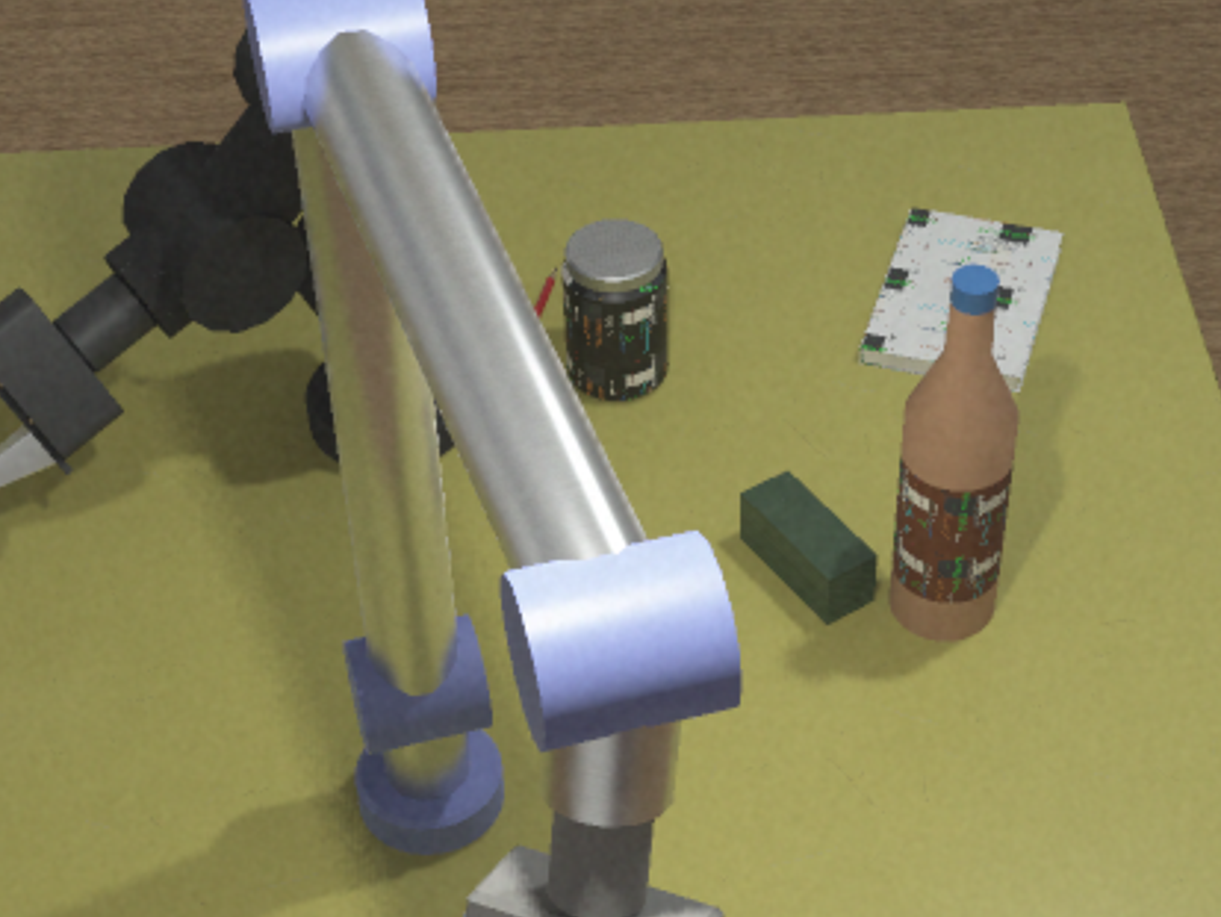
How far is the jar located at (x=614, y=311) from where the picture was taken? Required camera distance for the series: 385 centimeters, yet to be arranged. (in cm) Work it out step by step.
True size ≈ 7.9 cm
Endpoints: (564, 312), (667, 306)
Apparent size = √((667 - 564)² + (312 - 306)²) = 103 px
Focal length ≈ 2380 px
Distance = focal length · true size / apparent size = 2380 · 7.9 / 103 = 182.5 cm
